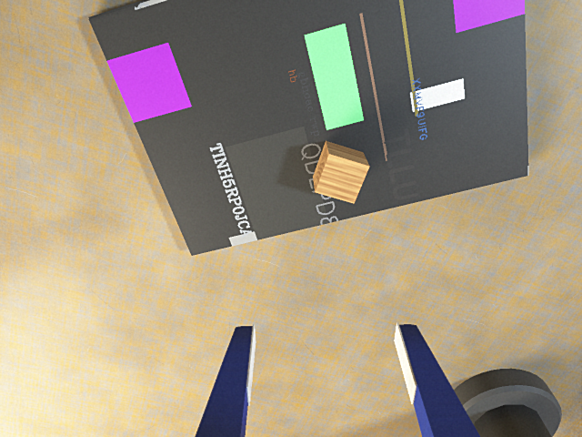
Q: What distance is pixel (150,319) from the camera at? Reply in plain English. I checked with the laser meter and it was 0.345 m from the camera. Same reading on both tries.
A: It's 0.345 m away.
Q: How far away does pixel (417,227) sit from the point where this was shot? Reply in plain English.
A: Depth: 0.309 m.
